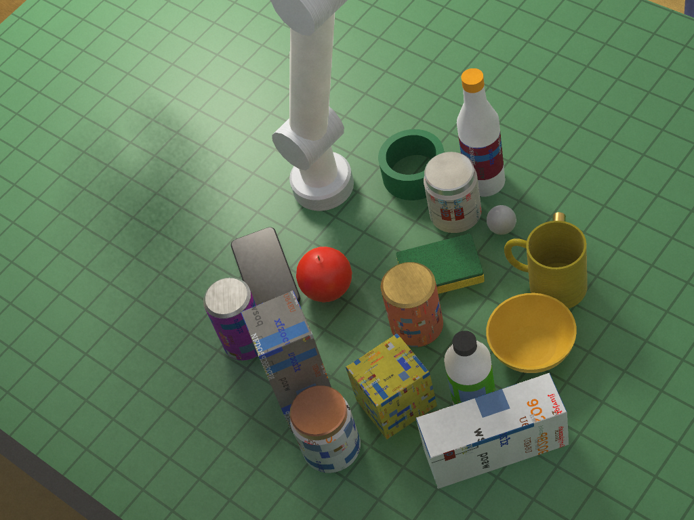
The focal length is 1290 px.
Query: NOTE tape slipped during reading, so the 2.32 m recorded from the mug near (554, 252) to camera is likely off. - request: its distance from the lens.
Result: 1.81 m
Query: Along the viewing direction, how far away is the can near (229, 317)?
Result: 1.73 m
